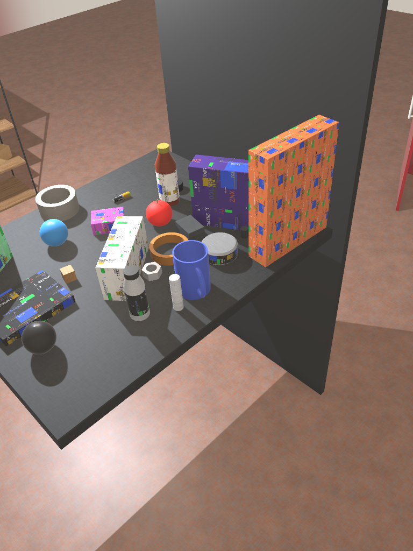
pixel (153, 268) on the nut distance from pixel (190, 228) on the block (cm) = 14.3
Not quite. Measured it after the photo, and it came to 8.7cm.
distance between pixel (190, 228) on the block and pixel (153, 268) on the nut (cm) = 8.7
